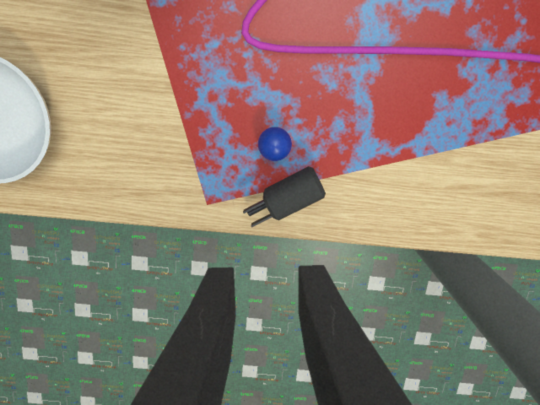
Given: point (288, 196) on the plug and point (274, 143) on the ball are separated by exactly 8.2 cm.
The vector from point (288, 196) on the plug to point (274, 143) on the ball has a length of 8.2 cm.
